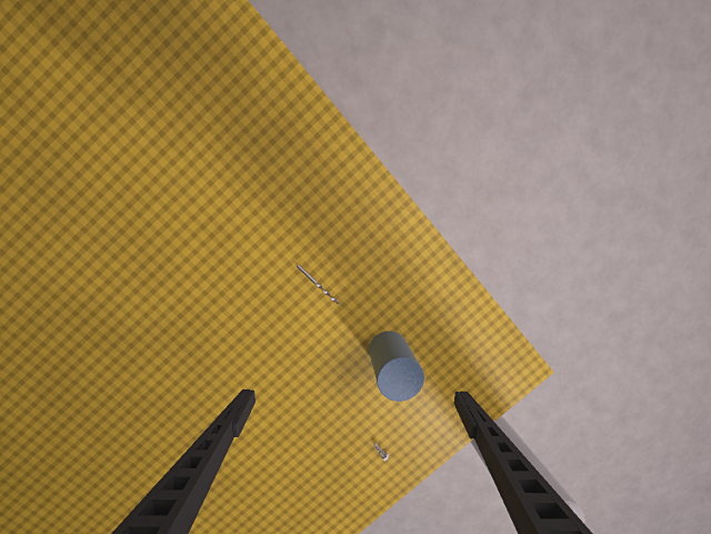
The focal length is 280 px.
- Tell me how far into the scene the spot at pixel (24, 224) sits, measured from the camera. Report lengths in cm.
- The spot at pixel (24, 224) sits about 31.7 centimeters away.
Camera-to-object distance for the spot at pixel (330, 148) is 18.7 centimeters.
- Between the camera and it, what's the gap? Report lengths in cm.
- The answer is 18.7 centimeters.
